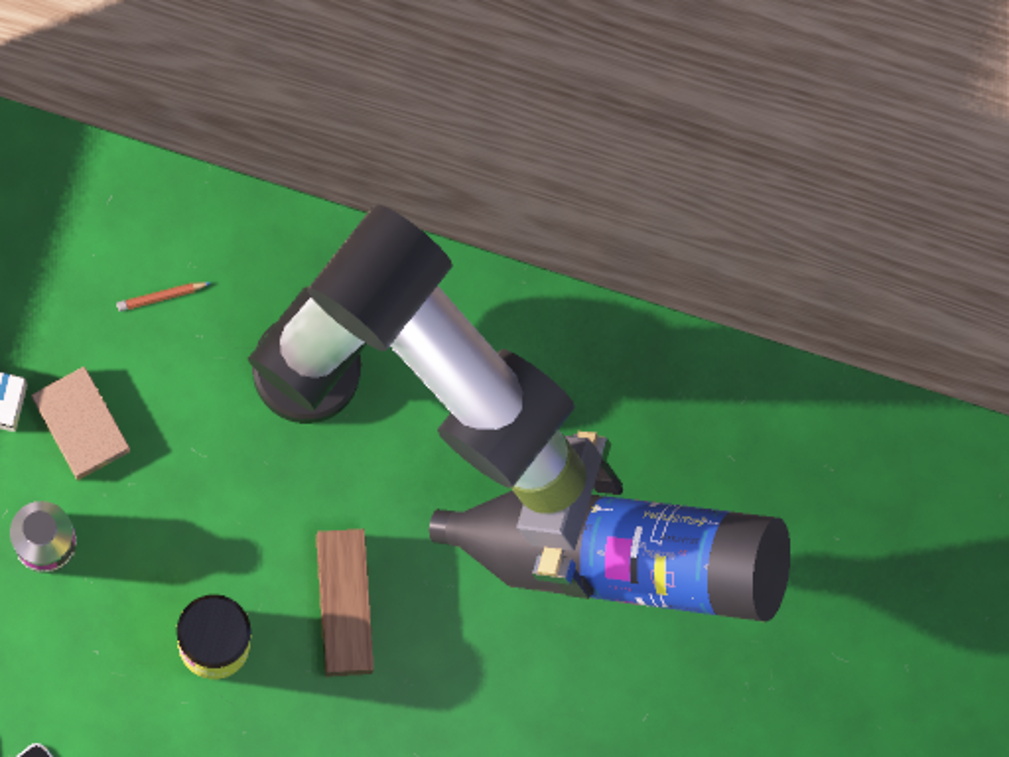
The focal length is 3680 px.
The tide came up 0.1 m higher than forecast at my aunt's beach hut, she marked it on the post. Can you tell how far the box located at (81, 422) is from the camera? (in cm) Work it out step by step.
Real span ≈ 5.4 cm
Opposite edges: (55, 437), (107, 408)
Span in the image = sqrt((107 - 55)^2 + (437 - 408)^2) = 60 px
Depth = focal length * real span / span in the image = 3680 * 5.4 / 60 = 331.2 cm
